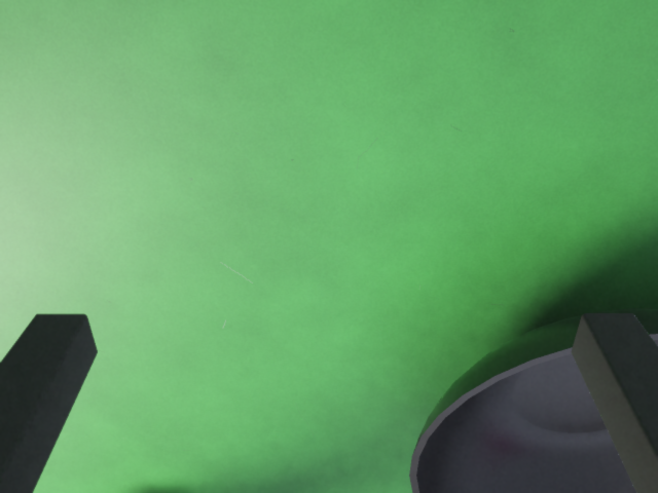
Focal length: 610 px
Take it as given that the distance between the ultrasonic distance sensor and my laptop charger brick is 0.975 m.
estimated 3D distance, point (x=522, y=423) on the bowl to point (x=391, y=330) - 0.09 m
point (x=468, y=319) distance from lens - 0.259 m
